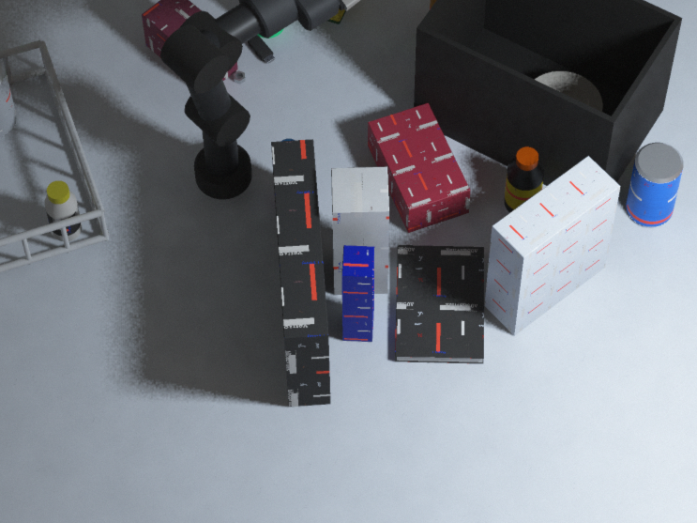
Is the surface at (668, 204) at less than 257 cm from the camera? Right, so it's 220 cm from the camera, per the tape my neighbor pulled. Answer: Yes.
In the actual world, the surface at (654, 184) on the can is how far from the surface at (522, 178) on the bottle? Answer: I get 13 cm.
